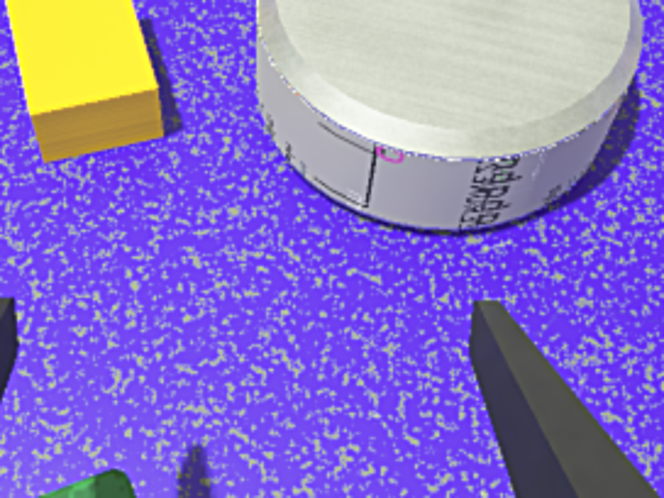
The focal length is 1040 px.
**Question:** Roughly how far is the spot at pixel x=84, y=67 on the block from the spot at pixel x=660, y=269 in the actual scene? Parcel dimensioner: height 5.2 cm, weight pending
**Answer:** 13.6 cm

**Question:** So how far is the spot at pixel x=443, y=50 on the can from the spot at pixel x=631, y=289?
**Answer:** 6.7 cm

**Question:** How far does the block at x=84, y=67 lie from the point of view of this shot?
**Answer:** 23.1 cm

